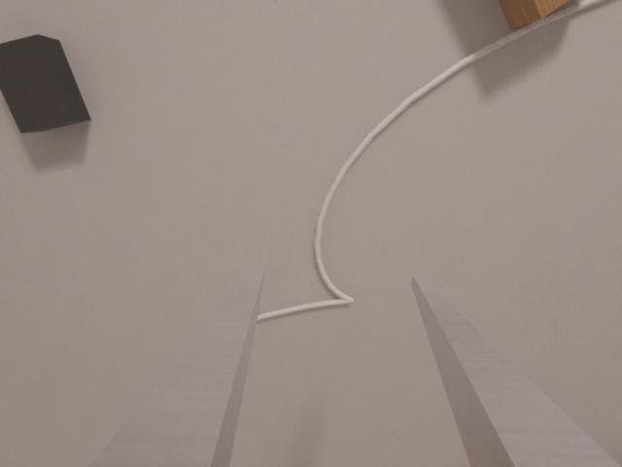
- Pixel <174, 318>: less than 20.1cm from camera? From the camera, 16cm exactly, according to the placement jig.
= Yes.
